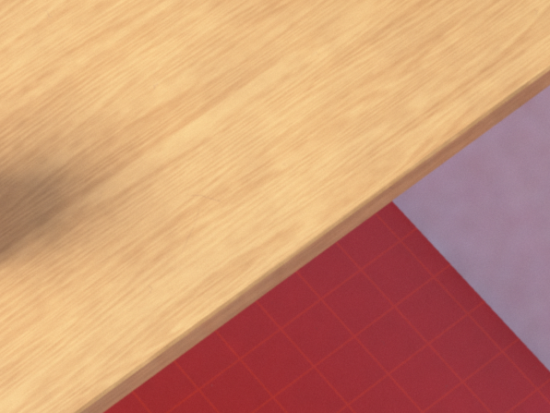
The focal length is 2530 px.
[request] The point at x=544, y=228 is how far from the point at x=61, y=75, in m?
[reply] 0.65 meters
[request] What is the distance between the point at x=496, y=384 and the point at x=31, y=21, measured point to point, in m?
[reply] 0.83 meters
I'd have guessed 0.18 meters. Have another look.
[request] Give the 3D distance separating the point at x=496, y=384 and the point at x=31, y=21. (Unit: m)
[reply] 0.83 meters
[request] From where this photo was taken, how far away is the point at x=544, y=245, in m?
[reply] 2.27 meters
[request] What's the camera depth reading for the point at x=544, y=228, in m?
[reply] 2.25 meters
